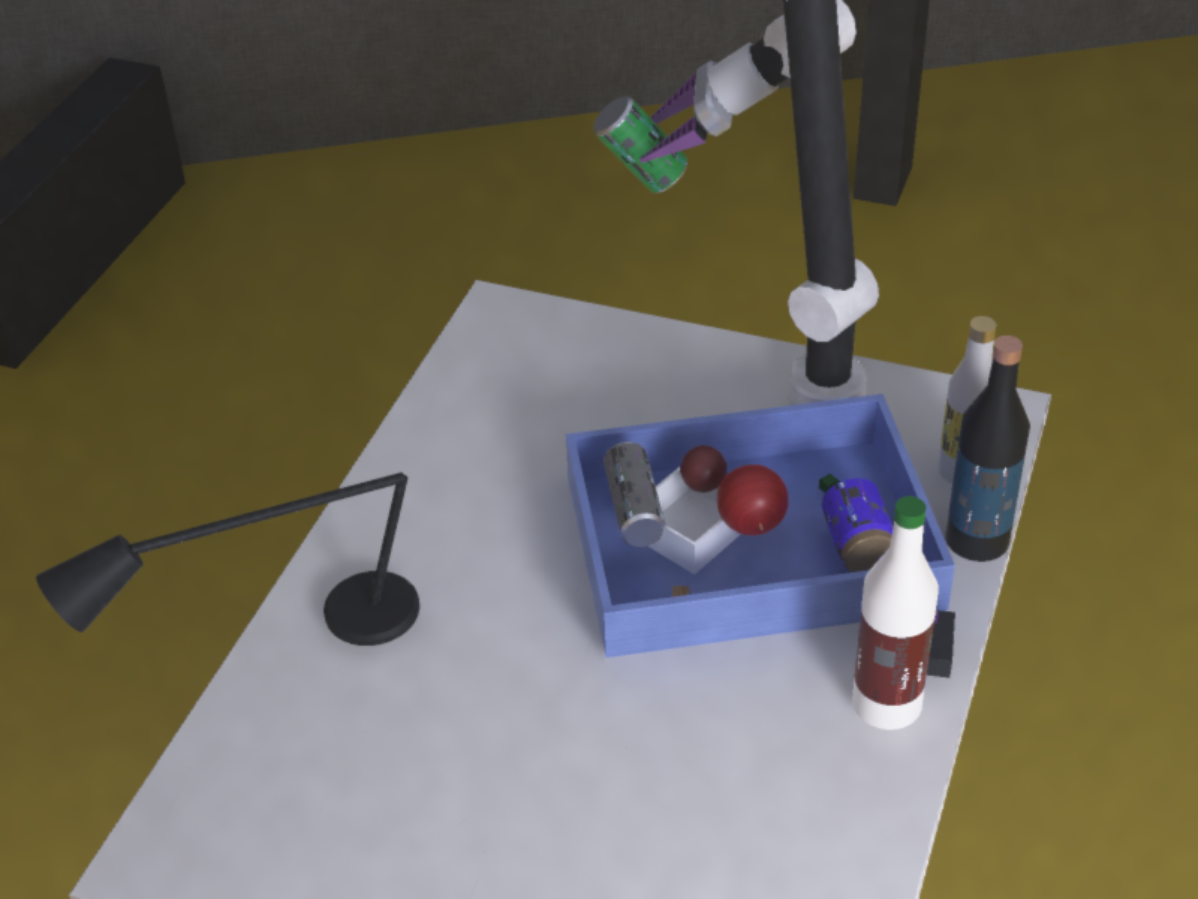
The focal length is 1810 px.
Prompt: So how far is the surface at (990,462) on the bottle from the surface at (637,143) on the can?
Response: 64 centimetres

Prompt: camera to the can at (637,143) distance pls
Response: 233 centimetres

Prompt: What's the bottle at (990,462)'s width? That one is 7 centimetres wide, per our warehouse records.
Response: 7 centimetres

